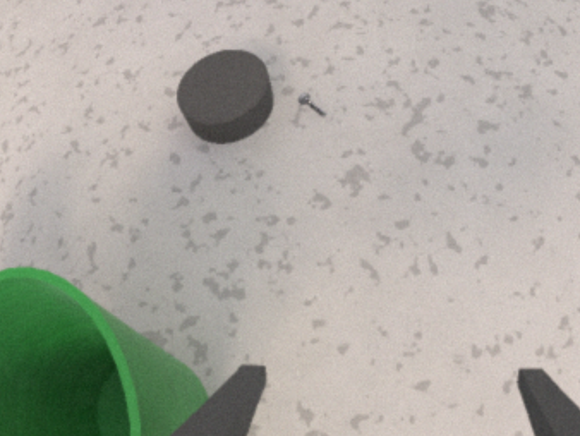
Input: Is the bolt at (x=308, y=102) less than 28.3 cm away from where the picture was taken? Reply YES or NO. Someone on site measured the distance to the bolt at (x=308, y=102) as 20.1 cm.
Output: YES
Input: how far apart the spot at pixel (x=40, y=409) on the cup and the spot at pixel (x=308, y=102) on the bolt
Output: I get 16.1 cm.
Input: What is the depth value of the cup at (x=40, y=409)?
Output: The depth is 13.5 cm.
